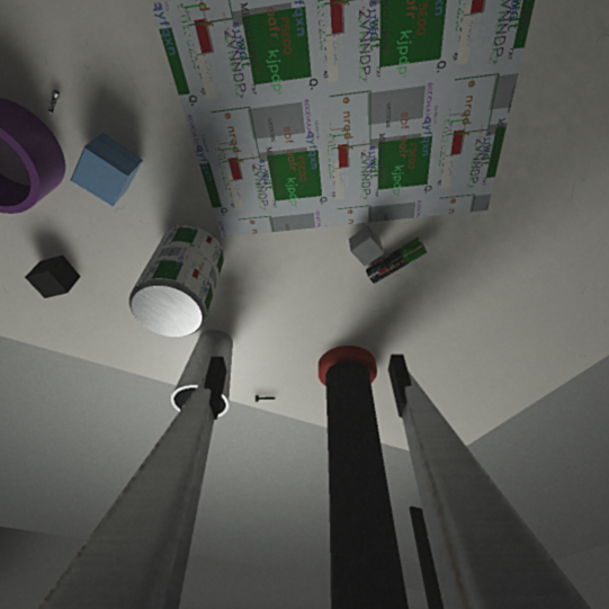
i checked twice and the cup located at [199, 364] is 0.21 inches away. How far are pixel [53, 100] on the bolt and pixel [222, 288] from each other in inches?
Approx. 10 inches.
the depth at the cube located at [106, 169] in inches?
Approx. 13 inches.
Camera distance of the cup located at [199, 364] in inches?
It looks closer to 18 inches, so I'd double-check that 0.21 inches.
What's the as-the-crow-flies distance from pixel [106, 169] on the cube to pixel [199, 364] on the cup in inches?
Approx. 10 inches.
